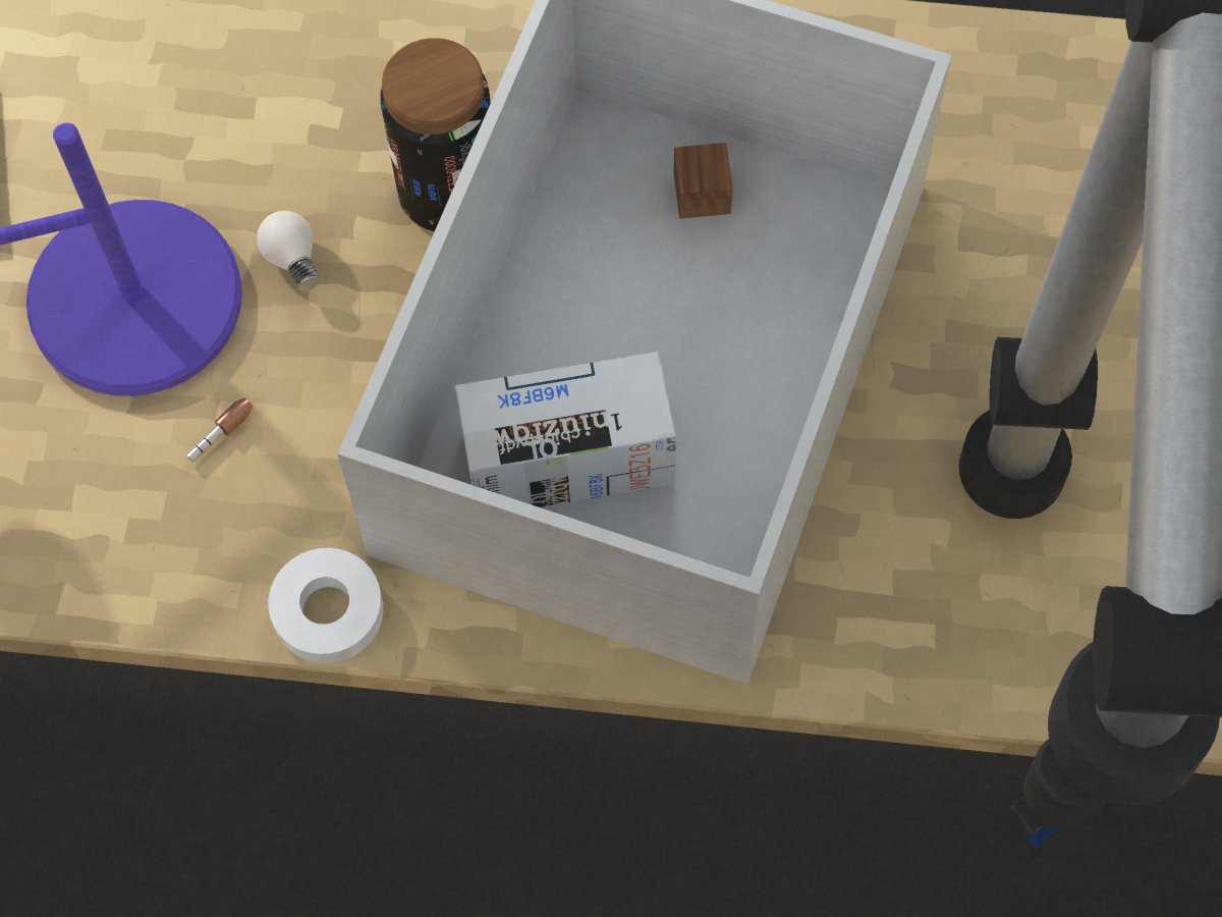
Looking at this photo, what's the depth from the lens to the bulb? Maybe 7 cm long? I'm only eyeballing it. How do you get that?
Physical size ≈ 4.8 cm
Edge pixels: (265, 219), (316, 270)
Apparent size = √((316 − 265)² + (270 − 219)²) = 72 px
Focal length ≈ 2480 px
Distance = focal length × physical size / apparent size = 2480 × 4.8 / 72 = 165.3 cm
